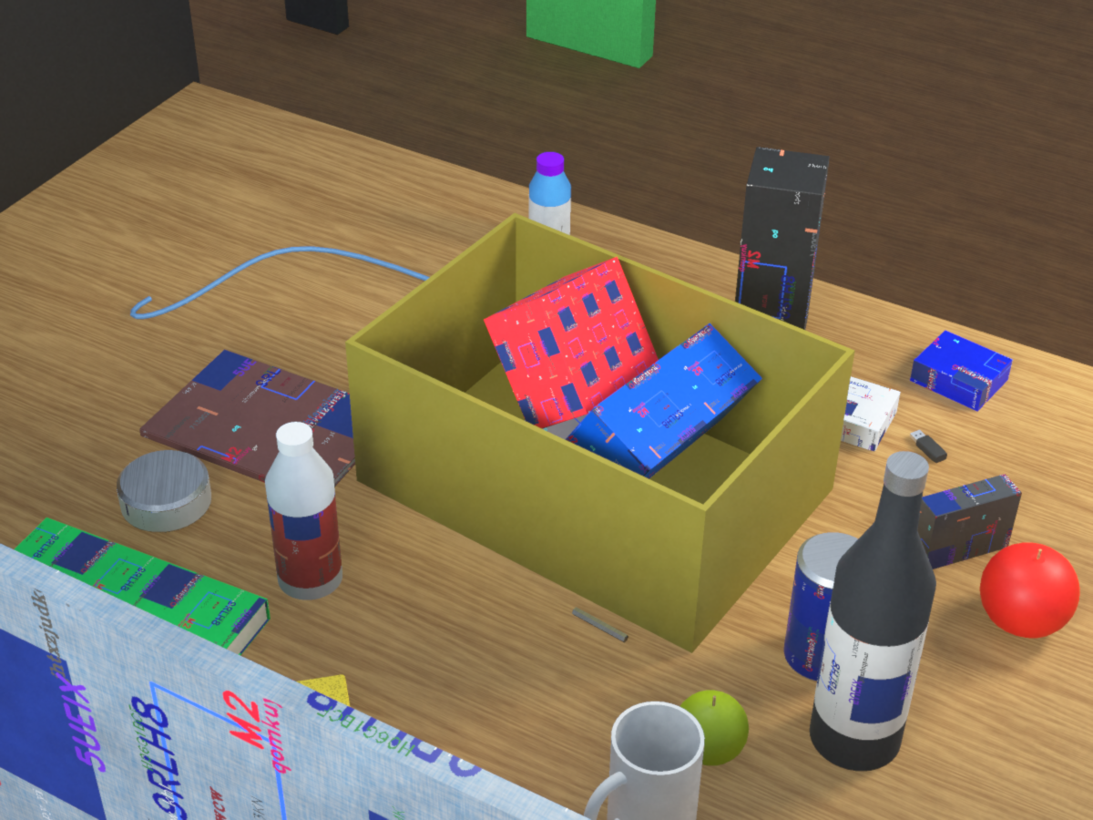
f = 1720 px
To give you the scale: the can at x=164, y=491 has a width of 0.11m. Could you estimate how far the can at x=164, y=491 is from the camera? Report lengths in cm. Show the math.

Actual size ≈ 11.0 cm (given)
Edge pixels: (119, 498), (209, 484)
Apparent size = √((209 − 119)² + (498 − 484)²) = 91 px
Depth = focal length × actual size / apparent size = 1720 × 11.0 / 91 = 207.9 cm
